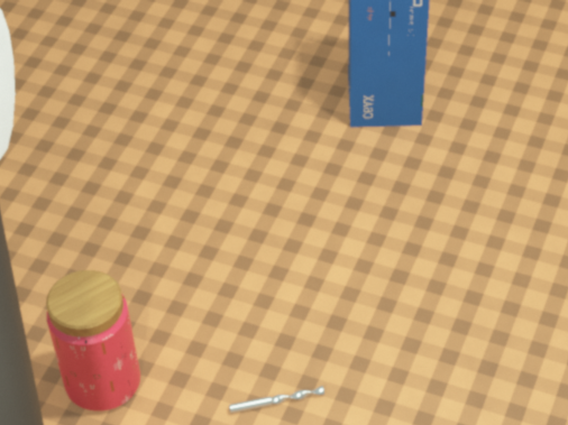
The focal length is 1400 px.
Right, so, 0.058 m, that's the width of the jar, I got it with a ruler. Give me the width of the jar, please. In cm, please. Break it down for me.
Actual span ~ 5.8 cm (from the question)
So the width is 5.8 cm.
